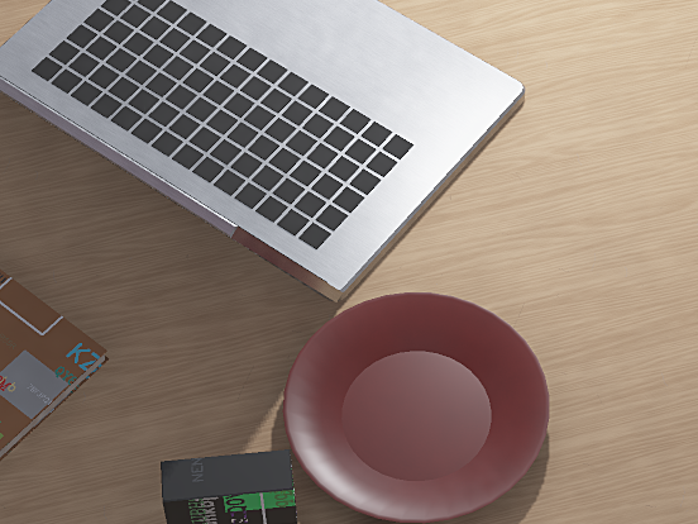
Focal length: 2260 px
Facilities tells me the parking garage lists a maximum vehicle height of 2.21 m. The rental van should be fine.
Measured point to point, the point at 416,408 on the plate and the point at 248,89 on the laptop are 0.29 m apart.
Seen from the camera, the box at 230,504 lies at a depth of 1.38 m.
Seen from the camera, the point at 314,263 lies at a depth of 1.54 m.
